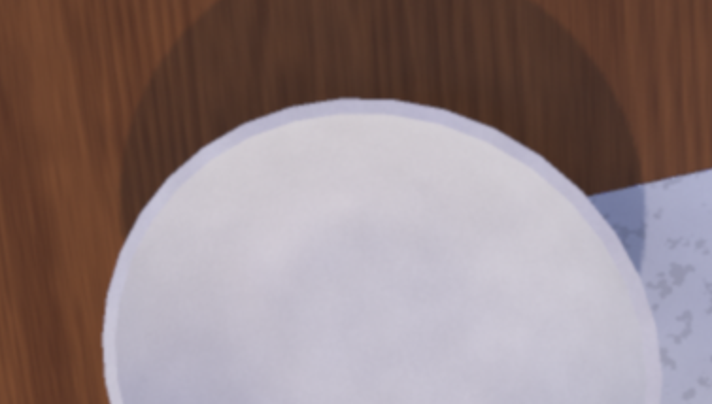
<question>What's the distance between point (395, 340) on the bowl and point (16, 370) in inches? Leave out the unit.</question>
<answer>4.1</answer>
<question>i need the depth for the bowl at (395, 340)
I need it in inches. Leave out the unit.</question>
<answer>10.6</answer>
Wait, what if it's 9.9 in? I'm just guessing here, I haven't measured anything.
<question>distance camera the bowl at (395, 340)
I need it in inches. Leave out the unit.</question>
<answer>10.6</answer>
